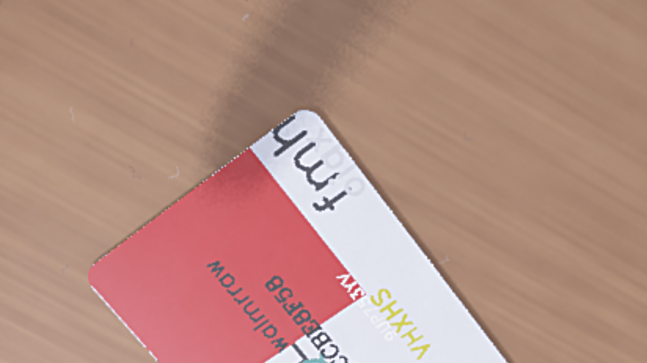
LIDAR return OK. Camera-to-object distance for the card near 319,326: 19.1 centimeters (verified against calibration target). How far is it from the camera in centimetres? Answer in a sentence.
The camera is 19.1 centimetres from the card near 319,326.
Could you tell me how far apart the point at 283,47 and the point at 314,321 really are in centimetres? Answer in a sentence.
It comes to 6.6 centimetres.
